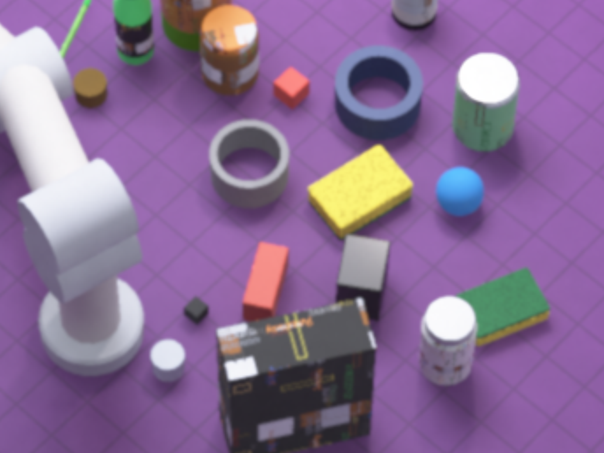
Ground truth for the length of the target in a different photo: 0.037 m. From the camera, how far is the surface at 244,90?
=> 3.44 m.
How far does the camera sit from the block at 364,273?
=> 3.24 m.
